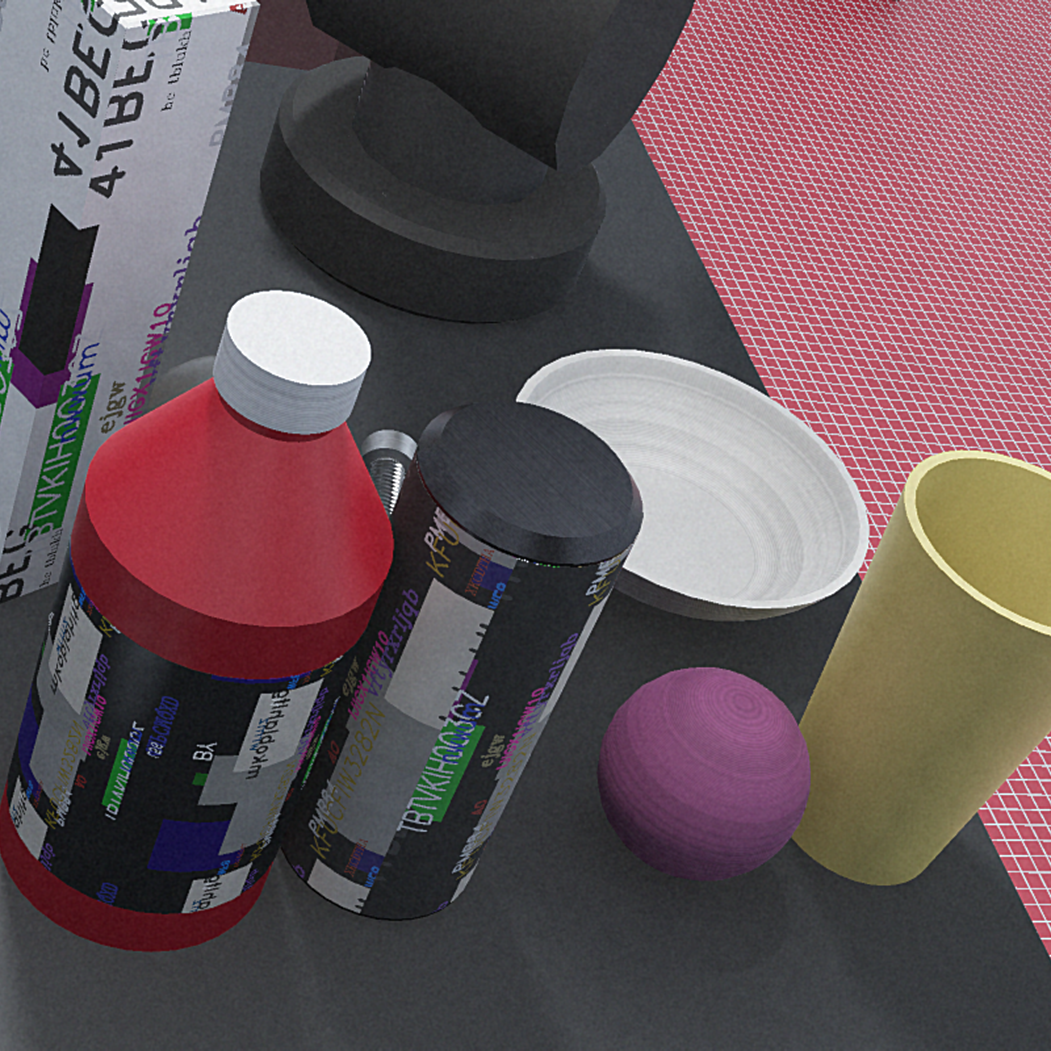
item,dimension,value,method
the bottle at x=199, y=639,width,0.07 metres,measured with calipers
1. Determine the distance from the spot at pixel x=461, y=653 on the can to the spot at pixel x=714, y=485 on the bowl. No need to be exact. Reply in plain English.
0.27 metres
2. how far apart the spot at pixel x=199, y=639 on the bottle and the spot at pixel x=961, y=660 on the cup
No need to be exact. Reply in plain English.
0.22 metres
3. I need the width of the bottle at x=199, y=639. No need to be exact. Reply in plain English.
According to the information above, 0.07 metres.
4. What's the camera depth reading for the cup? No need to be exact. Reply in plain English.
The depth is 0.58 metres.
